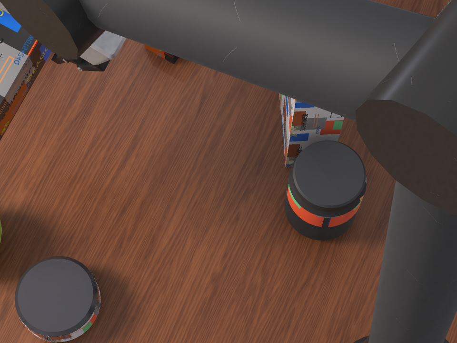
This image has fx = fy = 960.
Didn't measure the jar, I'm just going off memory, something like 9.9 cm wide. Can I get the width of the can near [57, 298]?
8.4 cm
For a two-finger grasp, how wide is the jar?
7.7 cm
